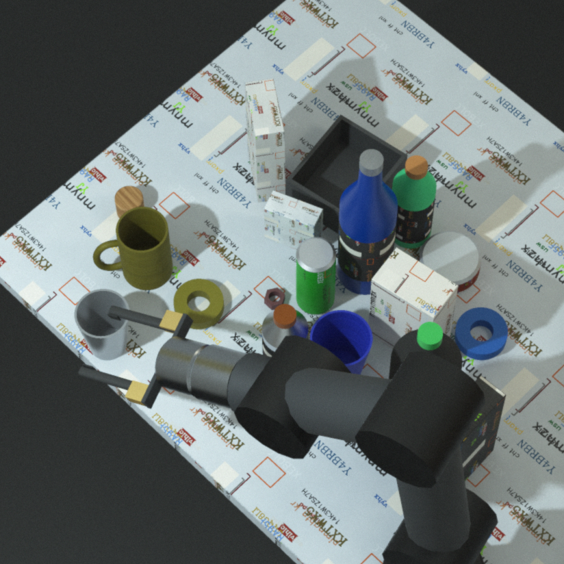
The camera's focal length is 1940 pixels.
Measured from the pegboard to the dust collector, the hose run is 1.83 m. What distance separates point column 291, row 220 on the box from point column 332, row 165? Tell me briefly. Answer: My estimate is 0.16 m.
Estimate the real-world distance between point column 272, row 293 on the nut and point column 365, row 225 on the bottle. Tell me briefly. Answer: I get 0.22 m.
